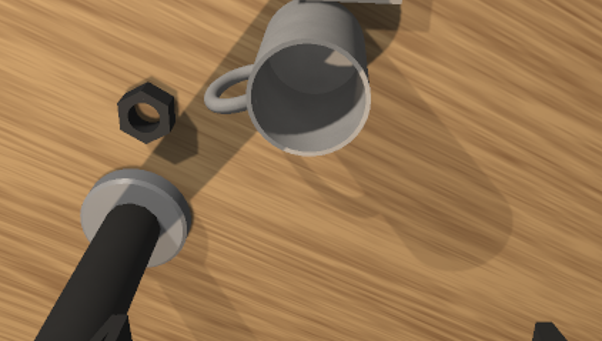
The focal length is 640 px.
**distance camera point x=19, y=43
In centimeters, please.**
Around 50 cm.

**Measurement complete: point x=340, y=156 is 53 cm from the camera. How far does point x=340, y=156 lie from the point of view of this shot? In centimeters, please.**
The depth is 53 cm.

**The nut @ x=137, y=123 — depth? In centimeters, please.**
51 cm from the camera.

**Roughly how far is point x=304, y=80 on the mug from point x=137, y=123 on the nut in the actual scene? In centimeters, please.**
Straight line: 14 cm.

